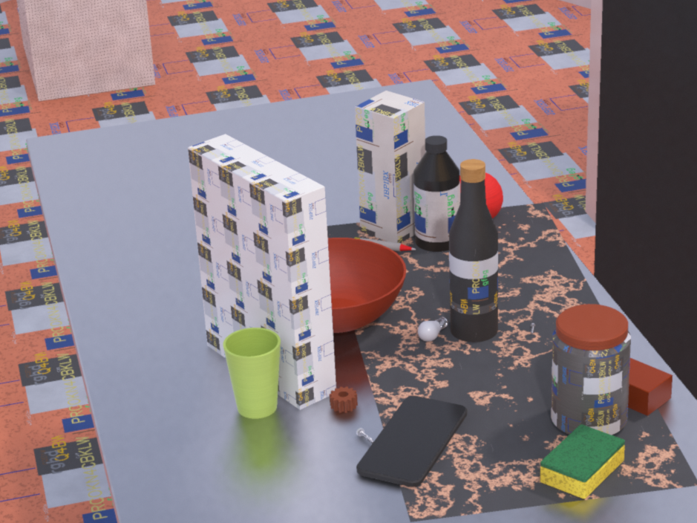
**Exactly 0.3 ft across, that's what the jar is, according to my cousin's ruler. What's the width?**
0.3 ft

